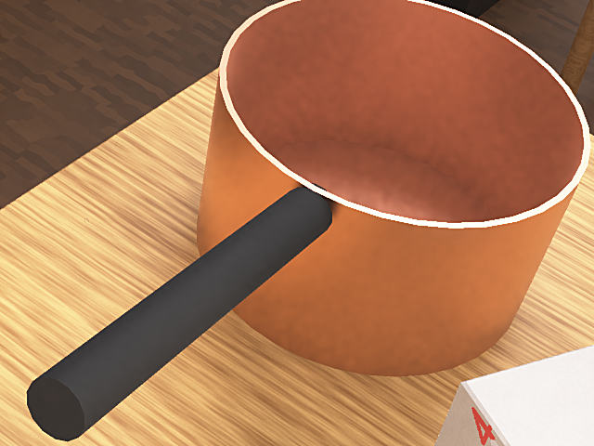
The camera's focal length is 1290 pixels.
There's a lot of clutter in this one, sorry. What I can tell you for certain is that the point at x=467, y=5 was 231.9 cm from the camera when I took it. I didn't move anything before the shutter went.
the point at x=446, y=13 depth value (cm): 72.5
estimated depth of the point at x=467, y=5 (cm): 231.9
